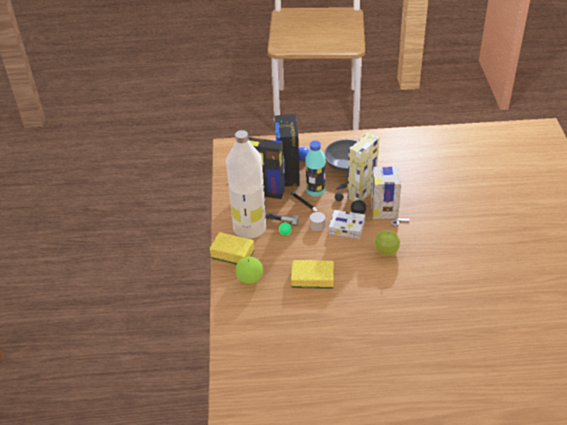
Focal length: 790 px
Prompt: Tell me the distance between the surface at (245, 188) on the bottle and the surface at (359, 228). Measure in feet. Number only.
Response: 1.1

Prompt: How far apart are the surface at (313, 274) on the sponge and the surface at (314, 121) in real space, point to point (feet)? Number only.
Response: 6.8

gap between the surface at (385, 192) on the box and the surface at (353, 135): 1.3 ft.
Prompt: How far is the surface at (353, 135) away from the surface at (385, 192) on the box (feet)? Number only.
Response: 1.3

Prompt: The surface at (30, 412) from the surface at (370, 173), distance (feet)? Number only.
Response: 5.2

